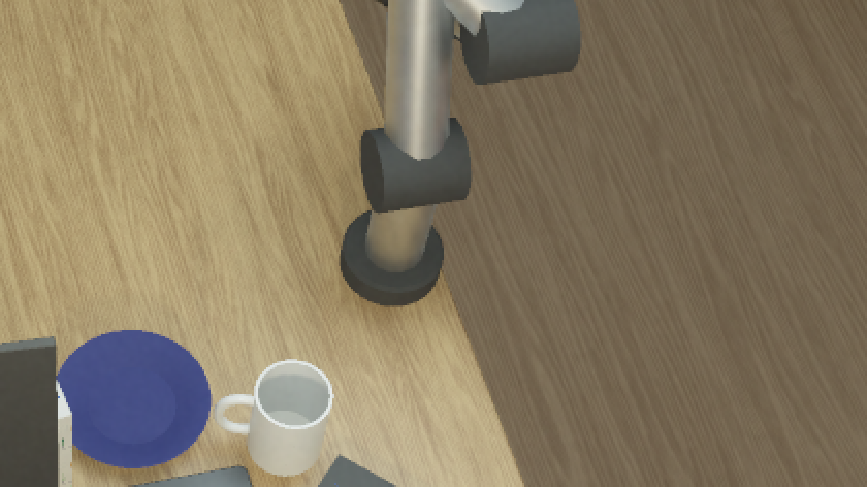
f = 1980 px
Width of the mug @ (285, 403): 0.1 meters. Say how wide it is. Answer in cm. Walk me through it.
True size = 10.0 cm, as given
There's nothing to calculate: the width is 10.0 cm.
